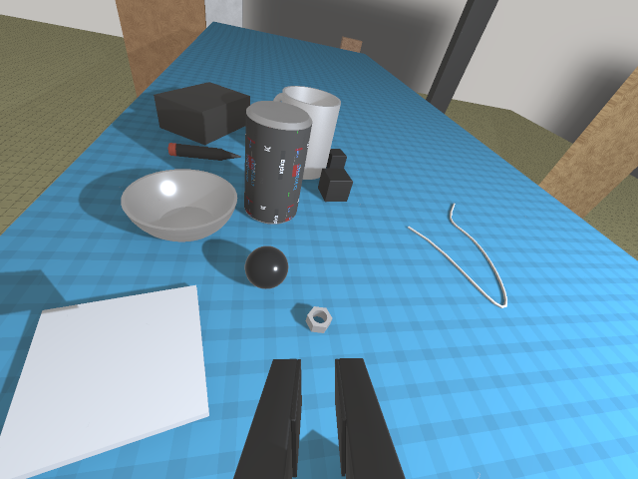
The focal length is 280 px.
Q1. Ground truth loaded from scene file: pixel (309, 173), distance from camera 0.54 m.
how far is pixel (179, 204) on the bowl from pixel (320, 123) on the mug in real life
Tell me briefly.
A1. 0.265 m

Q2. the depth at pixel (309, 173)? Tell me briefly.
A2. That's 0.54 m.

